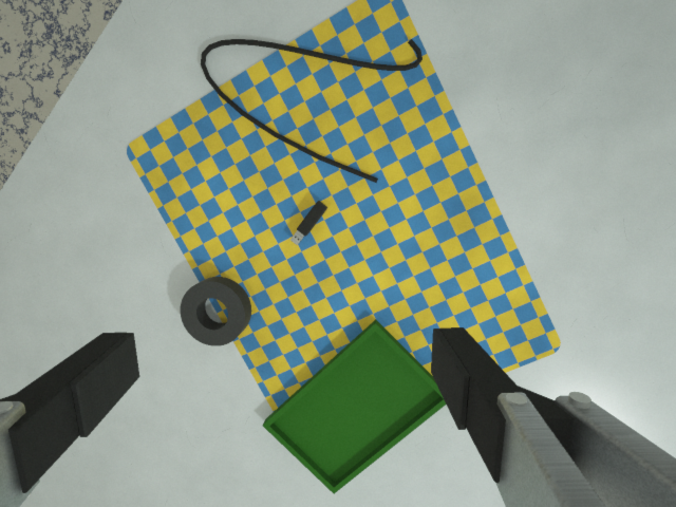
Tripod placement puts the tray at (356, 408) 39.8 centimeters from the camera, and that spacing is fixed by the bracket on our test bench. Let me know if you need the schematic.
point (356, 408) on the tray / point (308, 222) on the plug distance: 19.4 centimeters
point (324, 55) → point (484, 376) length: 31.3 centimeters
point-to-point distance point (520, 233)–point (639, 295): 11.8 centimeters
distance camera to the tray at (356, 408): 39.8 centimeters
